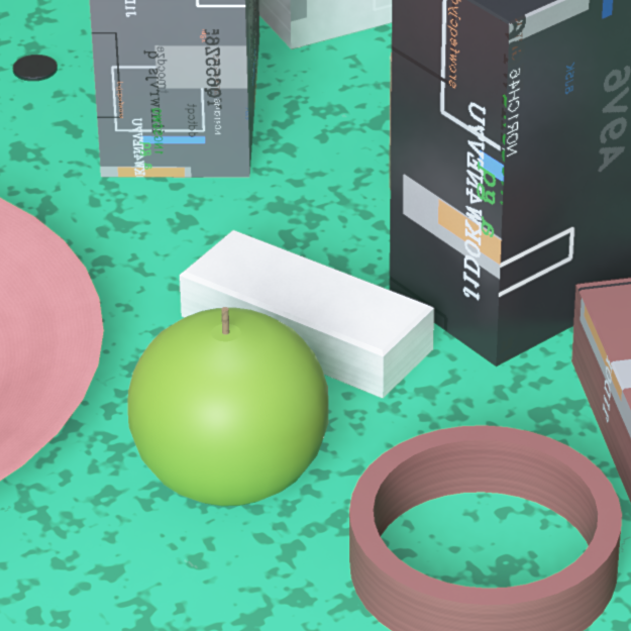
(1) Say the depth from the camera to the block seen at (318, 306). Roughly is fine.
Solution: About 102 centimetres
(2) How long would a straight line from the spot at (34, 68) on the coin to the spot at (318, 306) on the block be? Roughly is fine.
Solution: About 24 centimetres
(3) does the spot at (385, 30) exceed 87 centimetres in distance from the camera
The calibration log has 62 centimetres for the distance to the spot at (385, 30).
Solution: No
